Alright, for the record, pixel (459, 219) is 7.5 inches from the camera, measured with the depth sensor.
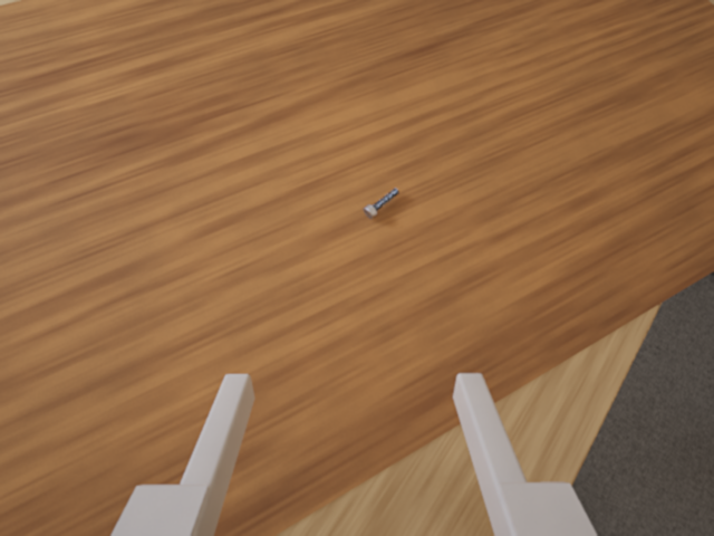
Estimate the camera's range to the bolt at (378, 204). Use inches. That's 7.2 inches.
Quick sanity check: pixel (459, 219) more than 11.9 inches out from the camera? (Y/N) N
